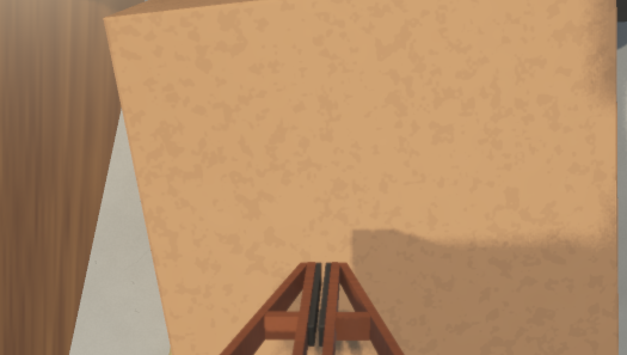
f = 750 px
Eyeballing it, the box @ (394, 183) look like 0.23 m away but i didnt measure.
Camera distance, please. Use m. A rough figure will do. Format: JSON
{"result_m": 0.2}

